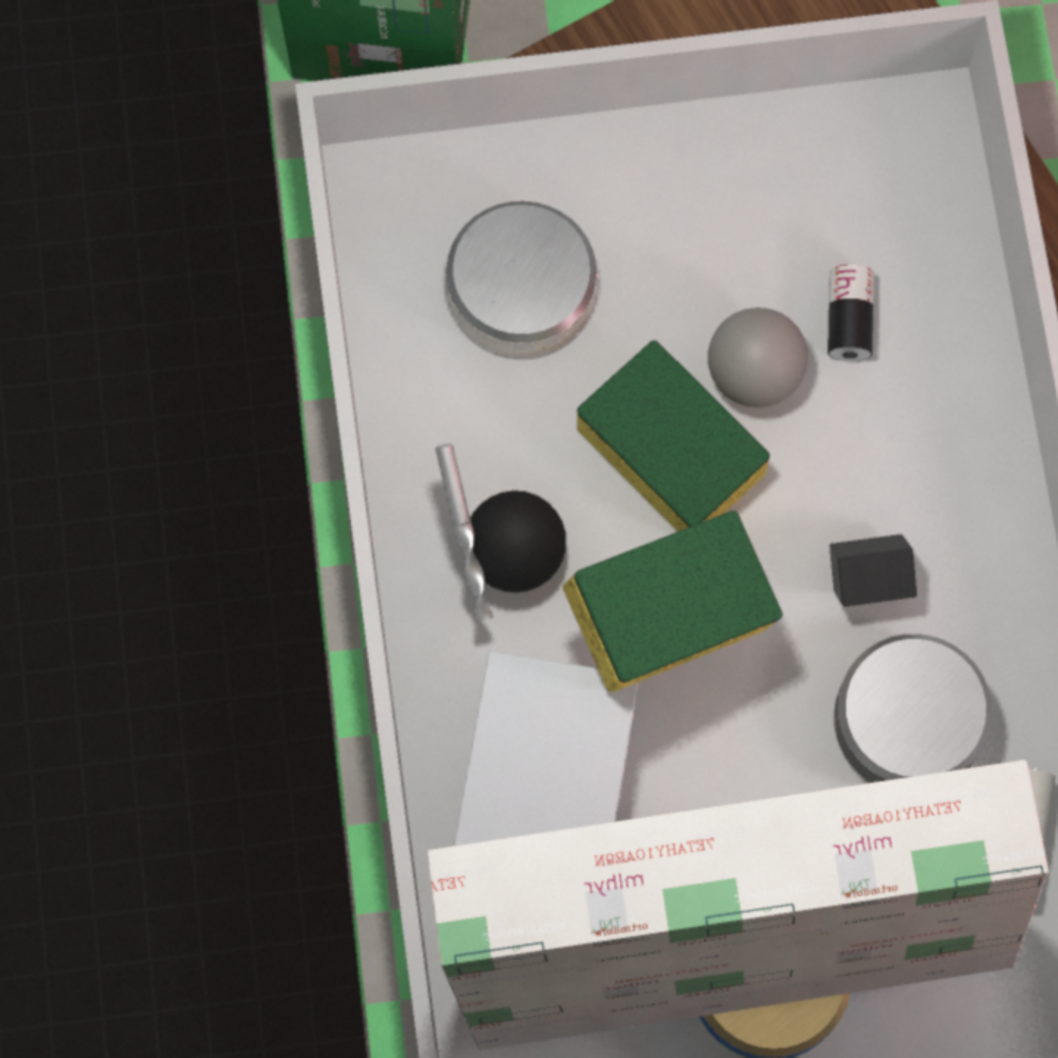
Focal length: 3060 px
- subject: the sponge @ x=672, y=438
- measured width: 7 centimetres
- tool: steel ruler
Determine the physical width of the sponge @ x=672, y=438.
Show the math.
Real size = 7.0 cm (your figure)
Answer: 7.0 cm
